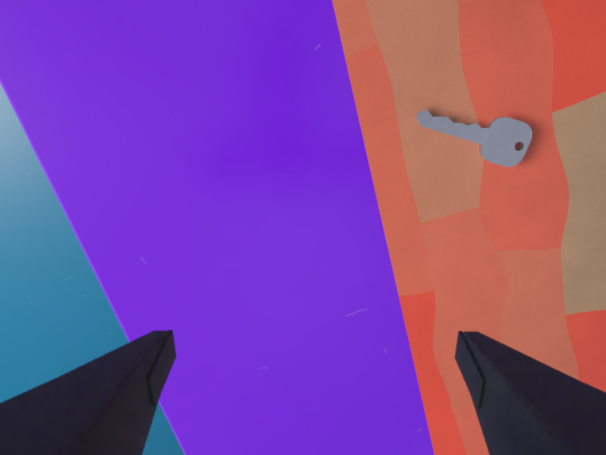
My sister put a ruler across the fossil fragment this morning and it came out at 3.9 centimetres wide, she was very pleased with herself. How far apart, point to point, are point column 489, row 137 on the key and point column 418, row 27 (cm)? Approximately 5.5 centimetres
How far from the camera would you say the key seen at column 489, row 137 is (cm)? Approximately 20.2 centimetres
